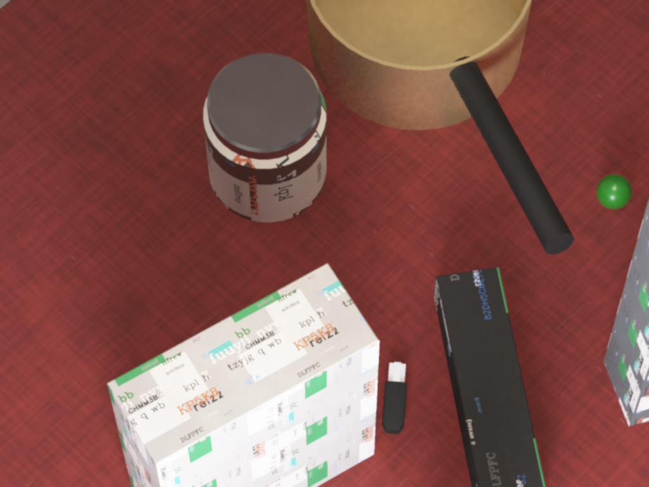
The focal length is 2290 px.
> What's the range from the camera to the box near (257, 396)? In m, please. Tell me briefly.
Around 1.42 metres.
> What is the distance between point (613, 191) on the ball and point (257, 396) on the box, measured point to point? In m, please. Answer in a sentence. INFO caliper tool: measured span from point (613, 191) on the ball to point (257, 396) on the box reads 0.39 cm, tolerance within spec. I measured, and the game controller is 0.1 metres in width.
I think there's been a mix-up: it looks like 0.39 metres, not 0.39 cm.
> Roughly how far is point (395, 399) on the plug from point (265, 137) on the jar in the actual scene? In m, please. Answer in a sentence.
I get 0.21 metres.
